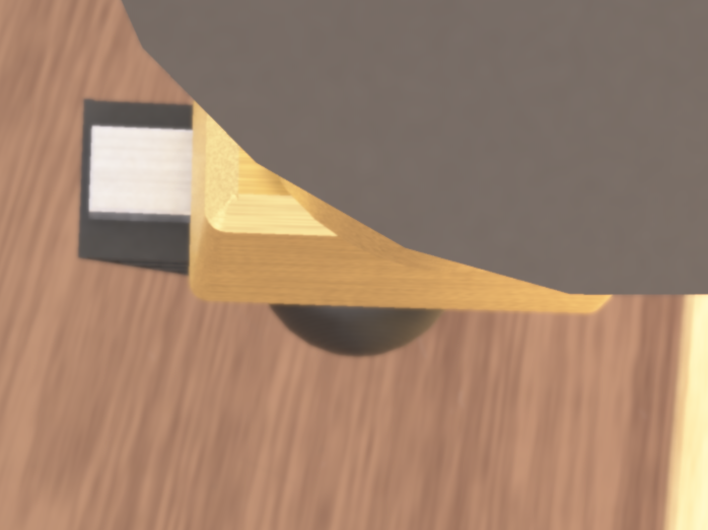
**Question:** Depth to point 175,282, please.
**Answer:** 151.9 cm

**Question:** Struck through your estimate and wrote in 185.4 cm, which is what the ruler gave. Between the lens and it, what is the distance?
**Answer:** 185.4 cm

